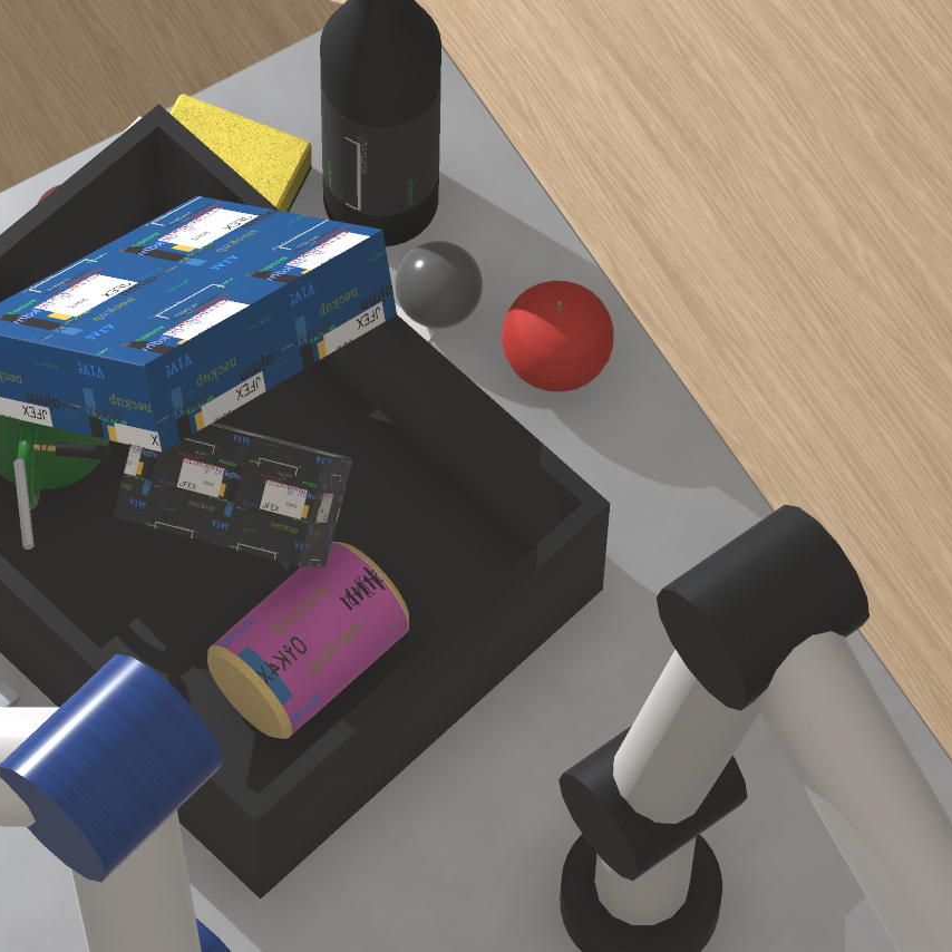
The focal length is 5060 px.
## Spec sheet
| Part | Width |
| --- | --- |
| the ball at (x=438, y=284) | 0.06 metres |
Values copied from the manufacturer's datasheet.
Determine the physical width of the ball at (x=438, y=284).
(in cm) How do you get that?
Actual size ≈ 6.0 cm (your figure)
No estimate is needed, so the answer is 6.0 cm.
